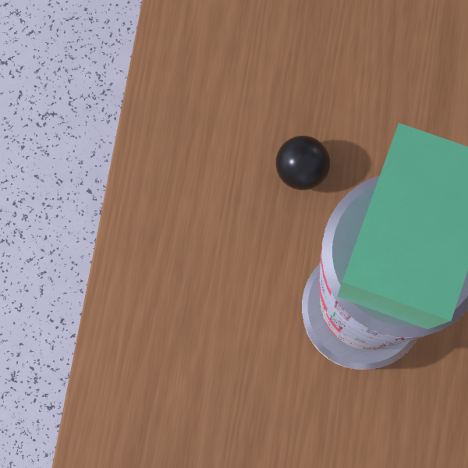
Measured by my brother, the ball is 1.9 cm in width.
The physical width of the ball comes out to 1.9 cm.
